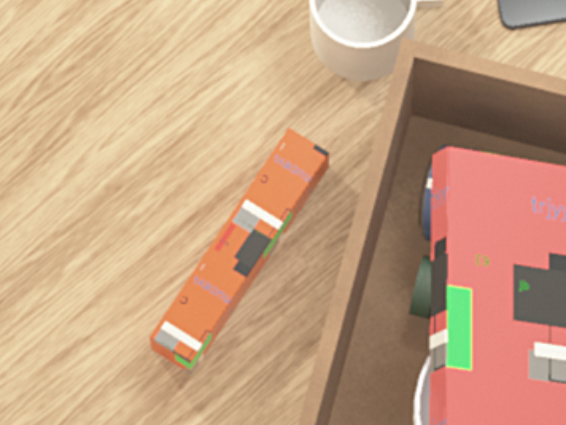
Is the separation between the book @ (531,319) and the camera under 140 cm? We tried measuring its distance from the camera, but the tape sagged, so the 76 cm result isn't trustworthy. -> No
